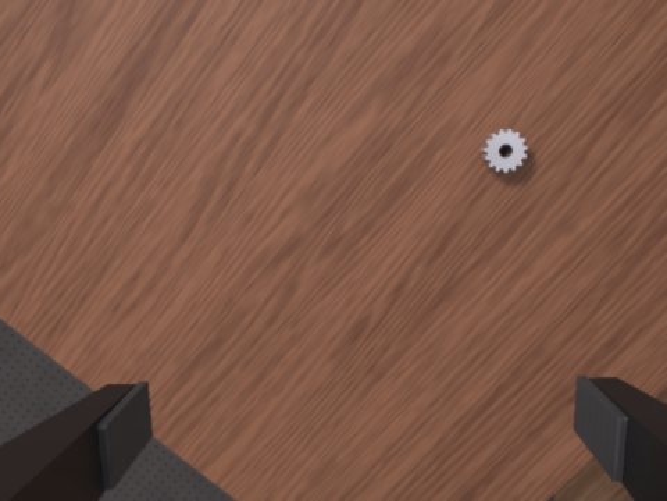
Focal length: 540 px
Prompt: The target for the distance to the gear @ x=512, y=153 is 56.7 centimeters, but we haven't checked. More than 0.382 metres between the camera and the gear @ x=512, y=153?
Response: No

